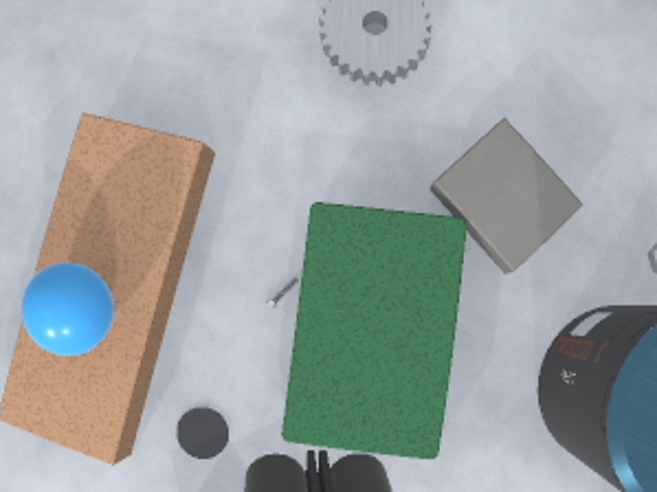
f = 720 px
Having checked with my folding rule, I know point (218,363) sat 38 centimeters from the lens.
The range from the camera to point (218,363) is 38 centimeters.
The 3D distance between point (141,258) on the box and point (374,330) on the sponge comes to 12 centimeters.
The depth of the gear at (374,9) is 37 centimeters.
